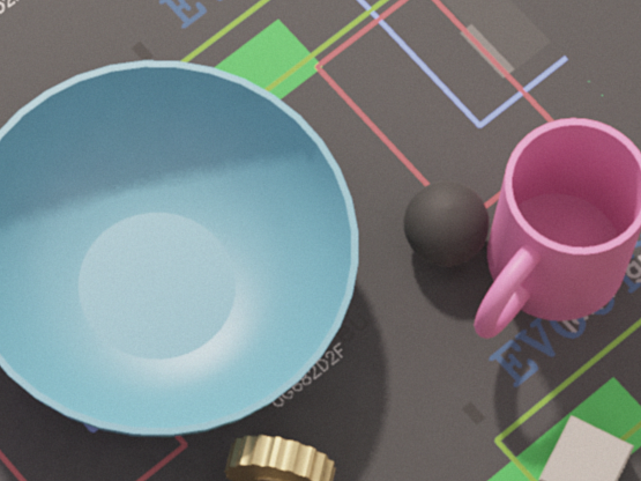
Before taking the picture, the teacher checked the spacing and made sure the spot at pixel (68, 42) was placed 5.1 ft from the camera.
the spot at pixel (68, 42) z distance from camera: 5.1 ft
